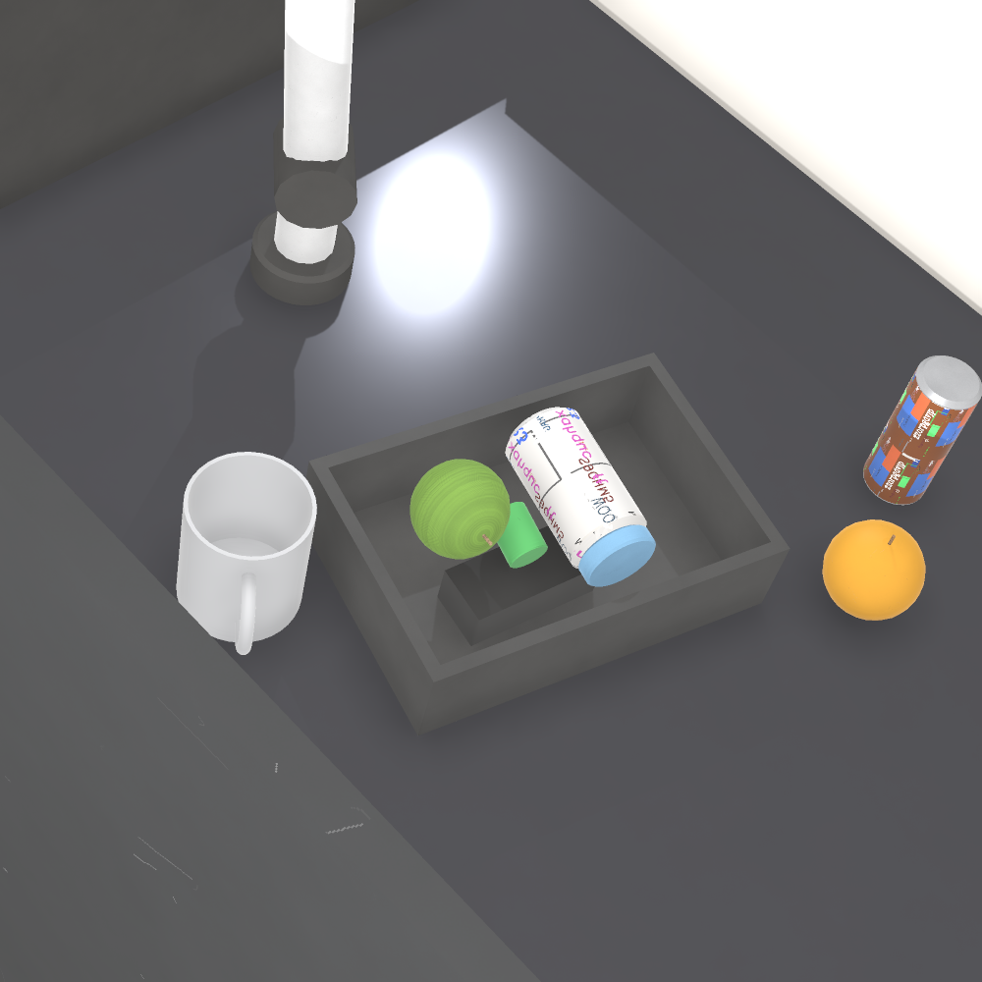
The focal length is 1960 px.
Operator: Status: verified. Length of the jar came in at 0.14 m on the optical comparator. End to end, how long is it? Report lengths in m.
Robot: 0.14 m
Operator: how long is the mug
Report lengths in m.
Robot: 0.14 m
